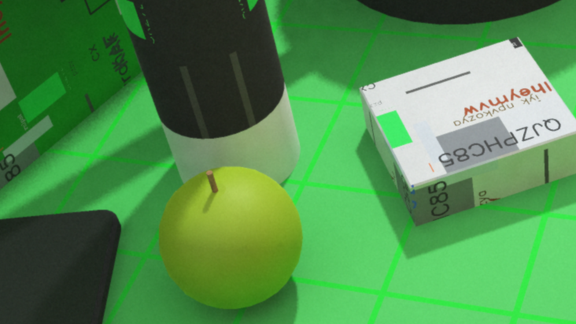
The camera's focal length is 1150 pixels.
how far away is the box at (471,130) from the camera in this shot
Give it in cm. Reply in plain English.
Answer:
The box at (471,130) has a depth from the camera of 50.4 cm.
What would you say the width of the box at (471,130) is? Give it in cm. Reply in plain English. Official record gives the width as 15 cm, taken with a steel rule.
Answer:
In reality, the box at (471,130) is 15 cm wide.
